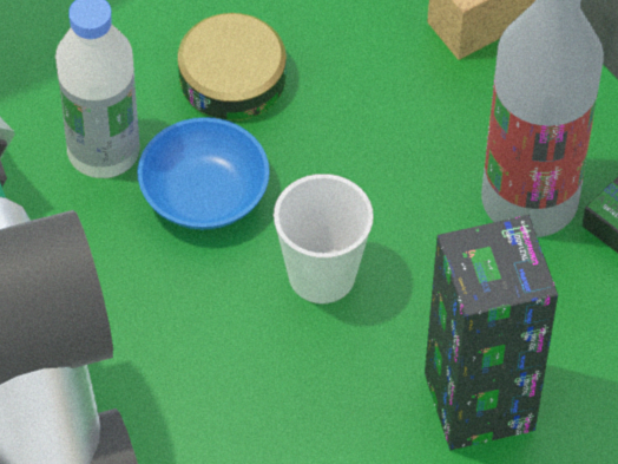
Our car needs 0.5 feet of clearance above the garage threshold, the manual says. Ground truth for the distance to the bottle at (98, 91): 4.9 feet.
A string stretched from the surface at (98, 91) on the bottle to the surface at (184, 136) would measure 0.3 feet.
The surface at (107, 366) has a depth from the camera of 4.9 feet.
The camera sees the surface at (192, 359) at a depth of 4.9 feet.
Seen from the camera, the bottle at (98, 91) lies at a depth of 4.9 feet.
